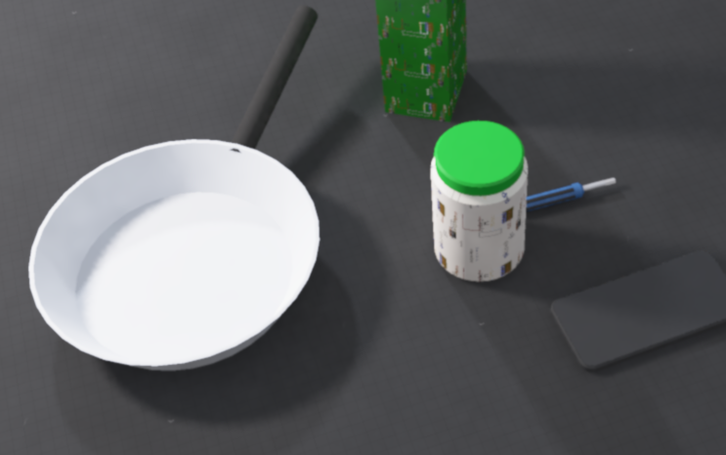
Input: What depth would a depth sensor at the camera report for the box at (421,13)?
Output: ~1.052 m
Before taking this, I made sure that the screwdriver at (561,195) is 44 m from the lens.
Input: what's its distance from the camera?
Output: Roughly 1.064 m. The 44 m figure must have the wrong number or unit.
